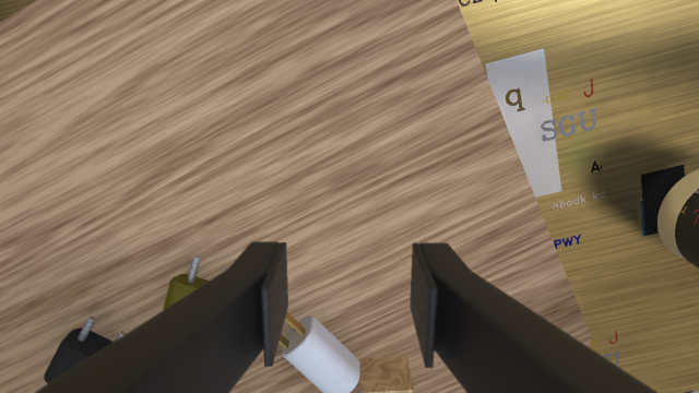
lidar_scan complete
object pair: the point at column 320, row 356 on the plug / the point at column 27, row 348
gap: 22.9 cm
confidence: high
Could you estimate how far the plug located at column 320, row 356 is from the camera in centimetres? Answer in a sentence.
The camera is 32.3 cm from the plug located at column 320, row 356.
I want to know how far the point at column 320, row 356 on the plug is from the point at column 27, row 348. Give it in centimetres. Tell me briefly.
22.9 cm
